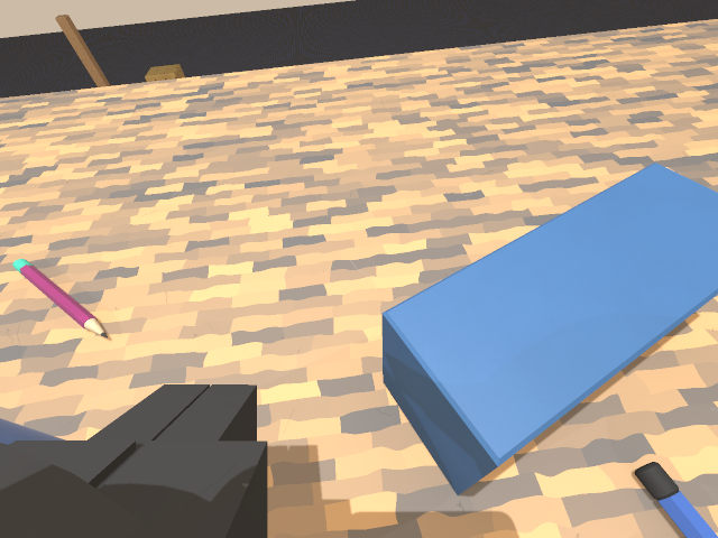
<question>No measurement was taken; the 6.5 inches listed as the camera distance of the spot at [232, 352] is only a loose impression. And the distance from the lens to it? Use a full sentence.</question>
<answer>In camera coordinates, the spot at [232, 352] has a depth of 7.8 inches.</answer>
